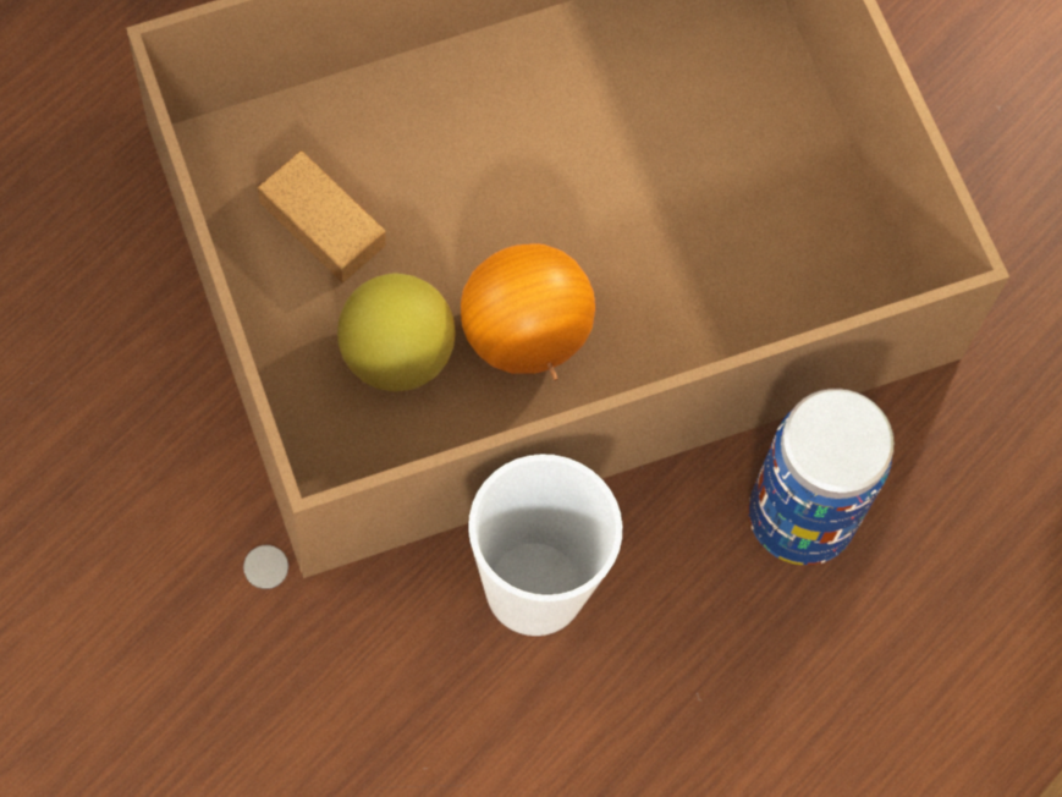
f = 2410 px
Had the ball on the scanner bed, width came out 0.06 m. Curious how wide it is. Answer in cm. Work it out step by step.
Actual size = 6.0 cm (from the question)
So the width is 6.0 cm.
